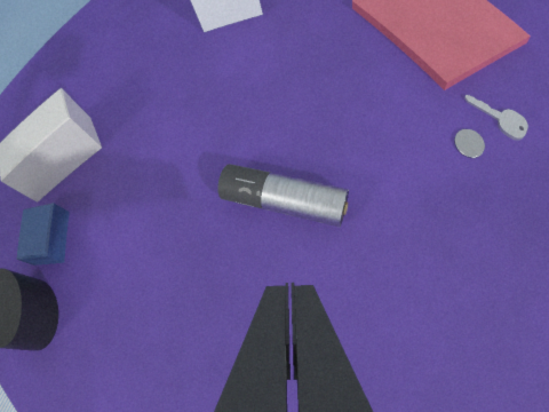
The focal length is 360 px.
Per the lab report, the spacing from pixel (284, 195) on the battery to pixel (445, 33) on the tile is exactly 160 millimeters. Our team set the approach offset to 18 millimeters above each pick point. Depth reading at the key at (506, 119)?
179 millimeters.
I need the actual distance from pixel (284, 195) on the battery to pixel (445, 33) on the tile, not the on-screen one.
Straight line: 160 millimeters.
